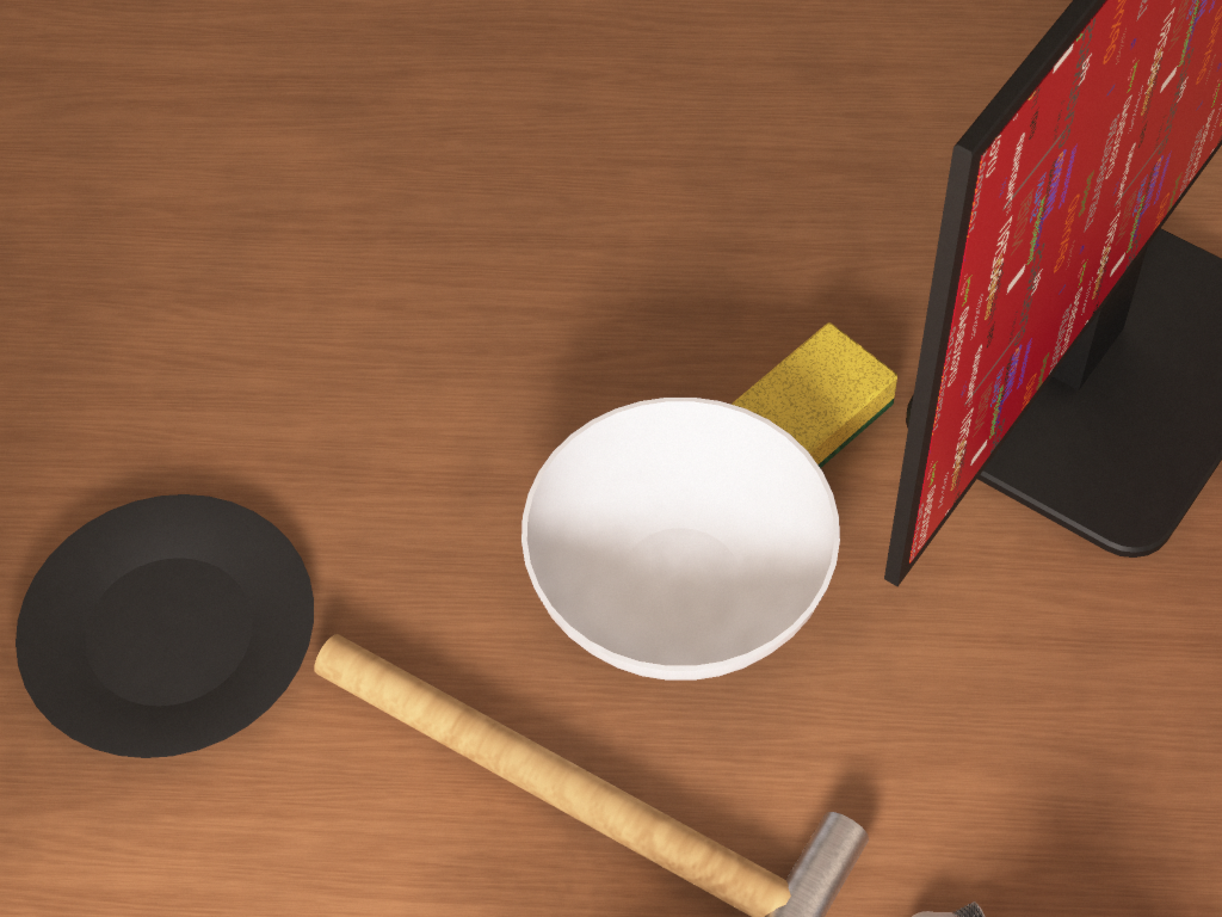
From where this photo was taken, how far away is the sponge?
128 centimetres
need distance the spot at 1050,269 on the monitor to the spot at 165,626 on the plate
53.6 centimetres
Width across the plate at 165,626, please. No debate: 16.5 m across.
That 16.5 m doesn't fit this picture. I'd estimate 16.5 centimetres.
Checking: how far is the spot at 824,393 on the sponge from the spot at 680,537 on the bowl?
12 centimetres
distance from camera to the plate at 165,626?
123.9 centimetres
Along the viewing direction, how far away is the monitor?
102.5 centimetres
